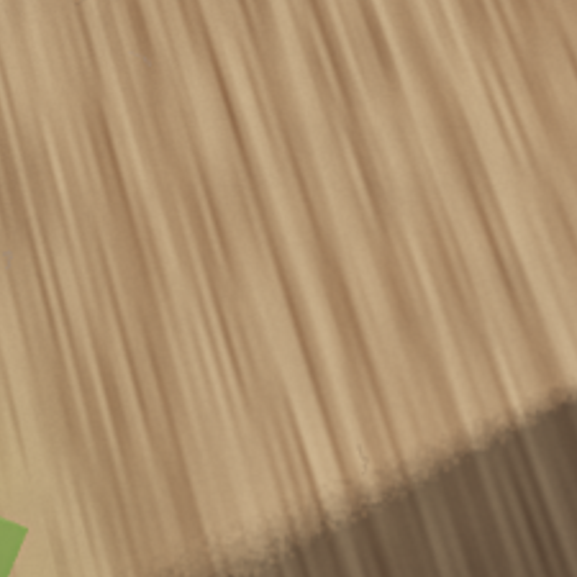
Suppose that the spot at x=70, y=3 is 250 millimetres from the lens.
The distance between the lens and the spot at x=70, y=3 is 250 millimetres.
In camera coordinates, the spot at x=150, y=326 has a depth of 220 millimetres.
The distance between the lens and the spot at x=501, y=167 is 212 millimetres.
